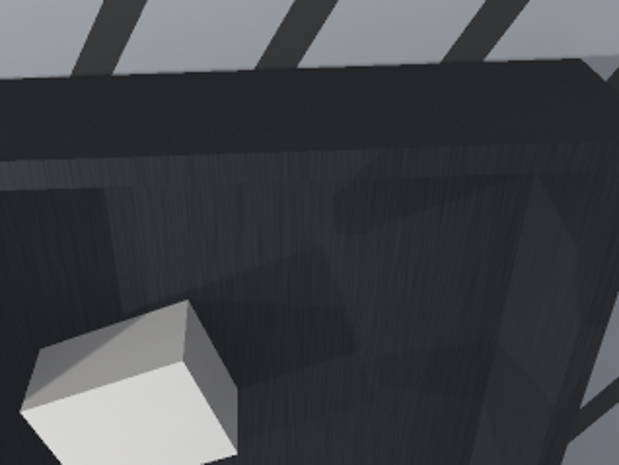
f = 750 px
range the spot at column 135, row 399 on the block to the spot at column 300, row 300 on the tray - 4.7 cm.
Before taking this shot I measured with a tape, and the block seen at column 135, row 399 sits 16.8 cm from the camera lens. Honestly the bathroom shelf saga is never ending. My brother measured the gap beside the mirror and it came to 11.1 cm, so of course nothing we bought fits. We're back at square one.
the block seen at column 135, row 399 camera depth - 16.8 cm.
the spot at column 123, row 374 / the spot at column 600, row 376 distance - 12.9 cm.
